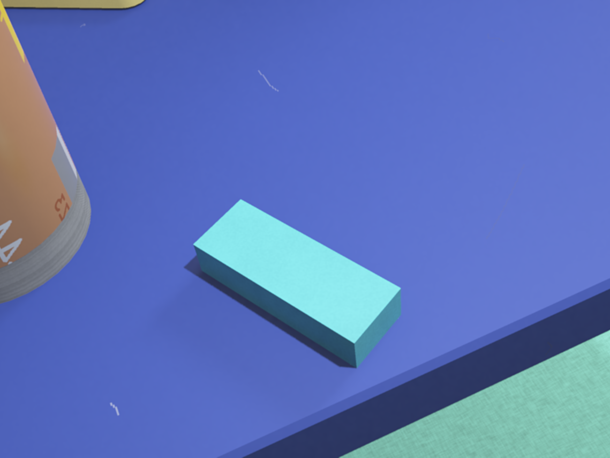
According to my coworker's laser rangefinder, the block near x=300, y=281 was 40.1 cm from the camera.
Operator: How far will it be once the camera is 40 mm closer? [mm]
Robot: 361 mm
